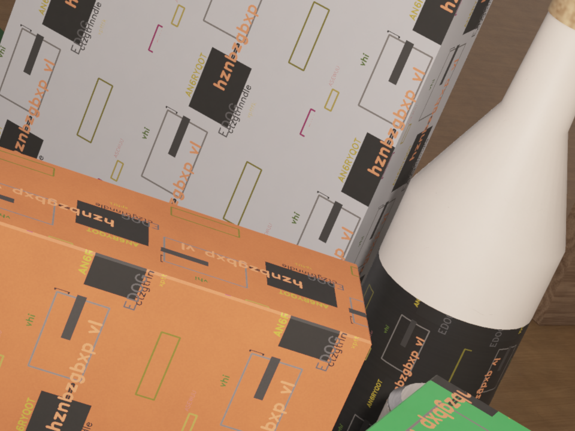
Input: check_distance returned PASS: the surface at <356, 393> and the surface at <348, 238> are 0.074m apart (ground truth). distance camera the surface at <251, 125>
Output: approximately 1.002m
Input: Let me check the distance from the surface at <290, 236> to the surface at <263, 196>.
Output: approximately 0.023m
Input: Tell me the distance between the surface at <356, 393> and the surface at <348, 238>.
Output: 0.074m
